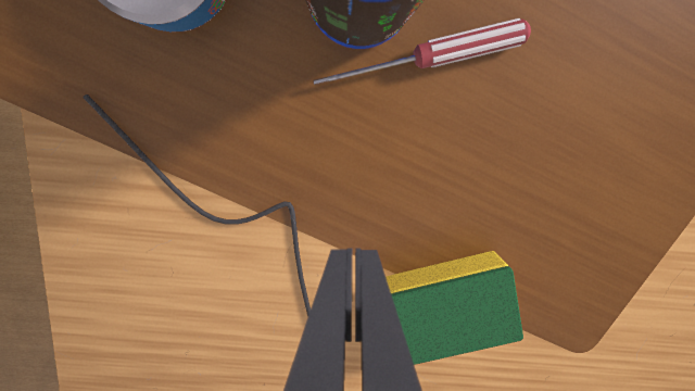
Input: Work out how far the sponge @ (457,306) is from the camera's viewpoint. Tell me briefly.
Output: Estimated at 260 mm.
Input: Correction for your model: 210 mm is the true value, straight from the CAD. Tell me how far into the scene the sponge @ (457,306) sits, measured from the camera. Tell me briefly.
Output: Depth: 210 mm.
